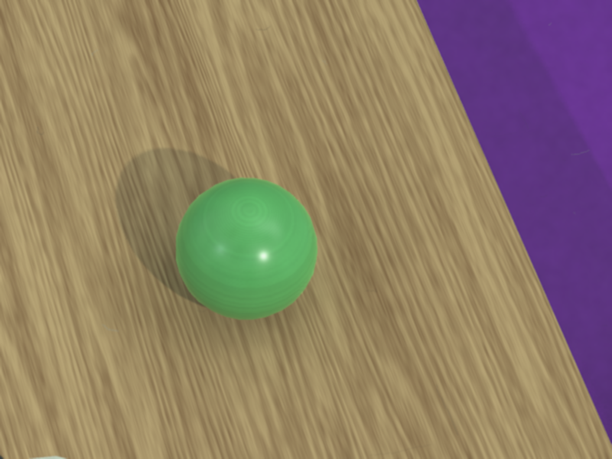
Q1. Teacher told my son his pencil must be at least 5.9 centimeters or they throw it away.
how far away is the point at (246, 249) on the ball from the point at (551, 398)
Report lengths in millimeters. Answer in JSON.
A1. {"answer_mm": 140}

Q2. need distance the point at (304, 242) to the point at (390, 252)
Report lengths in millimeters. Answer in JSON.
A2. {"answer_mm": 65}

